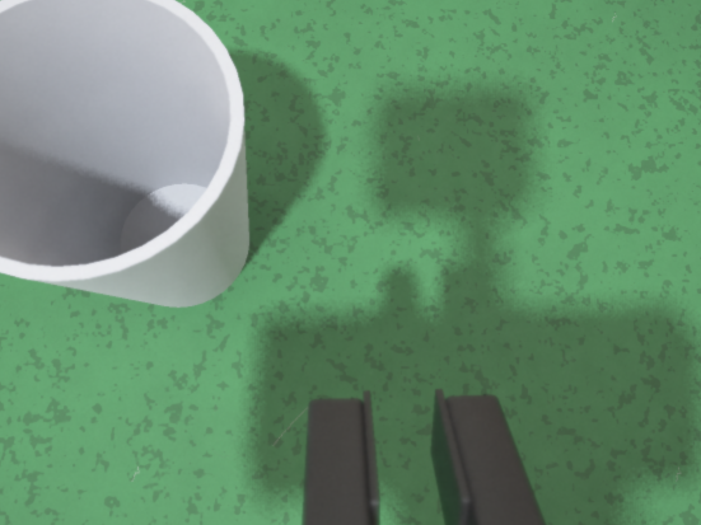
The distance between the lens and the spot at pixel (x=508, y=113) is 24.7 centimetres.
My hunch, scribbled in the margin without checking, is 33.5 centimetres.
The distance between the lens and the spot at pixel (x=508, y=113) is 24.7 centimetres.
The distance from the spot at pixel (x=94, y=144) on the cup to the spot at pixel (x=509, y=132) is 16.5 centimetres.
